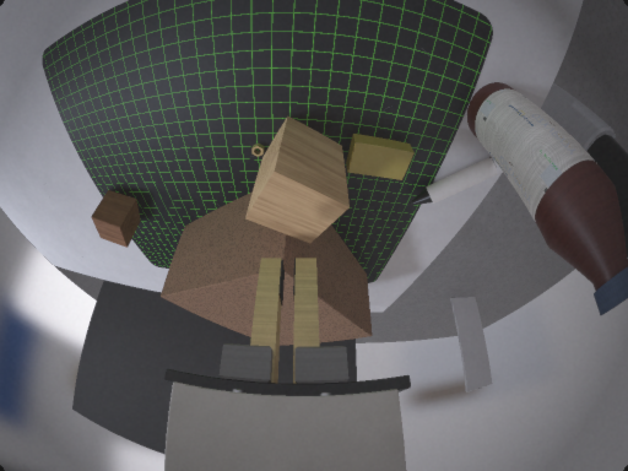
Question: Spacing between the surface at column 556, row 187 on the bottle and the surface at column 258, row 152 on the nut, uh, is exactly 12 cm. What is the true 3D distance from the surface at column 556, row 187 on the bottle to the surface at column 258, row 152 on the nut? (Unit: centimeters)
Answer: 12

